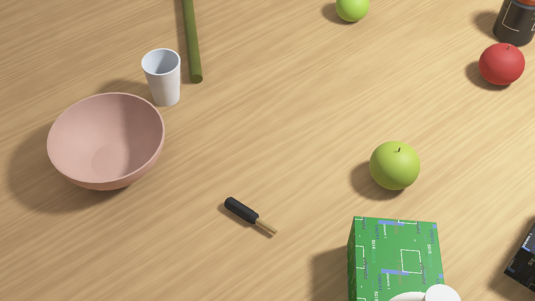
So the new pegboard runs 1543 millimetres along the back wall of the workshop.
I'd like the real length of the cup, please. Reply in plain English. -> The longest visible dimension of the cup is 103 millimetres.
